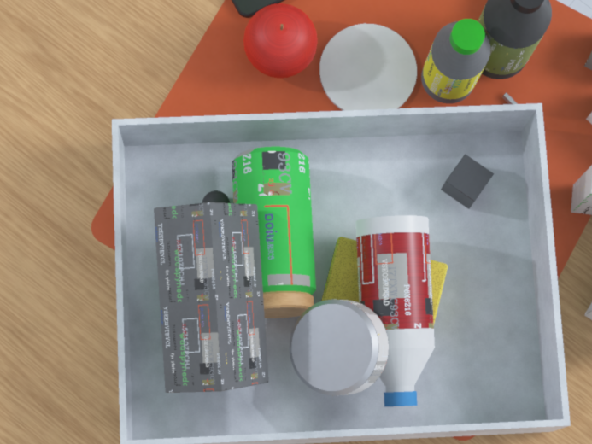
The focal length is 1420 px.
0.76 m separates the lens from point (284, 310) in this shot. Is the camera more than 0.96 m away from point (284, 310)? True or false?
false
